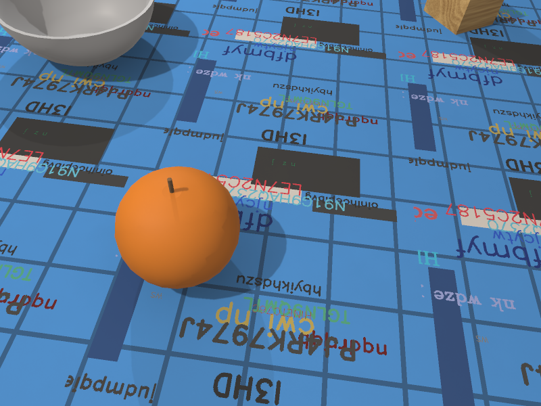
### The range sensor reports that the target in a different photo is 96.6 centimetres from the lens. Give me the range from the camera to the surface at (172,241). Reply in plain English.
The range from the camera to the surface at (172,241) is 23.6 centimetres.

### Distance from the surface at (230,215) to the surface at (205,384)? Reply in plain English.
The direct distance between the surface at (205,384) and the surface at (230,215) works out to 9.5 centimetres.

